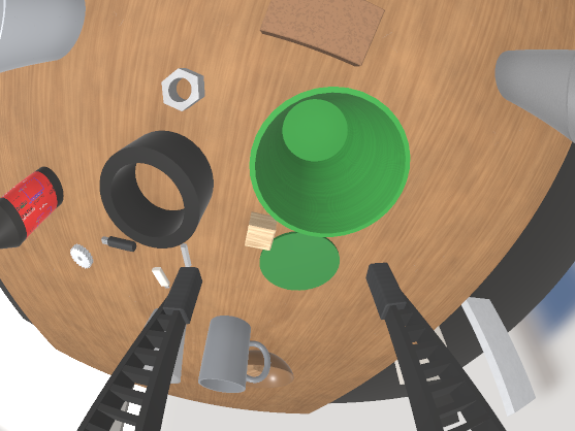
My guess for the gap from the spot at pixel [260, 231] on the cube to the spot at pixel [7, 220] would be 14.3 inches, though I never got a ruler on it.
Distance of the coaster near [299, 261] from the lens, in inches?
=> 11.3 inches
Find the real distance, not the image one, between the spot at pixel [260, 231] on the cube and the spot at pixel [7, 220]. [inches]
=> 11.4 inches
